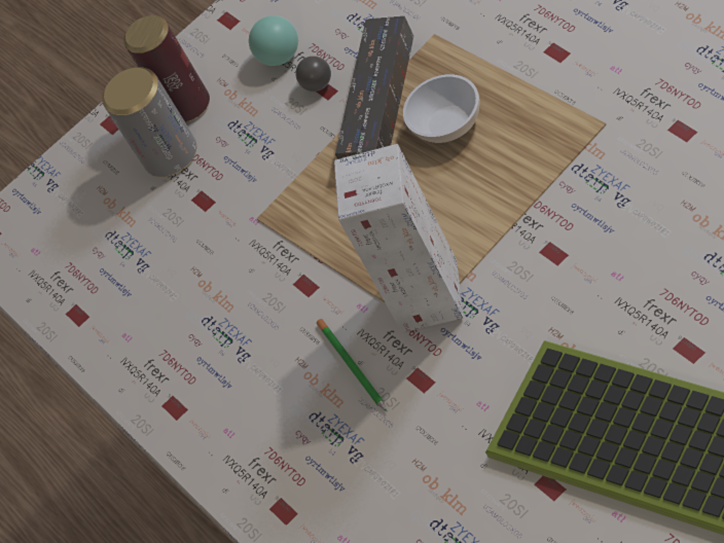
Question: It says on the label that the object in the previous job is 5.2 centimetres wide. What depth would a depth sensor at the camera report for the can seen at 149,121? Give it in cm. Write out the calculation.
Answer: True size ≈ 6.5 cm
Edges: (124, 138), (174, 105)
Apparent size = sqrt((174 - 124)^2 + (138 - 105)^2) = 60 px
Focal length ≈ 2150 px
Distance = focal length * true size / apparent size = 2150 * 6.5 / 60 = 232.9 cm
